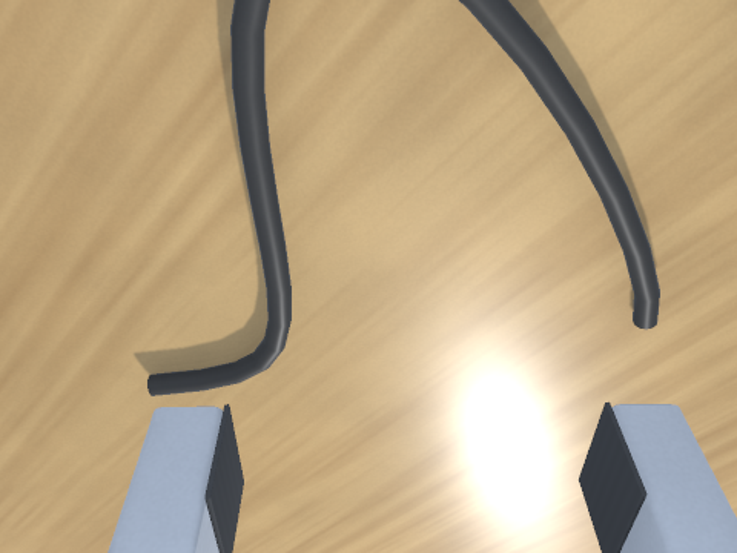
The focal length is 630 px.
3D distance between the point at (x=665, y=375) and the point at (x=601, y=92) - 10.3 centimetres.
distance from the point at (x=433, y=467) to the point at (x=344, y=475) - 3.2 centimetres.
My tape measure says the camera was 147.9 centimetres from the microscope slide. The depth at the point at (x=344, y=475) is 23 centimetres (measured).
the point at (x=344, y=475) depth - 23 centimetres.
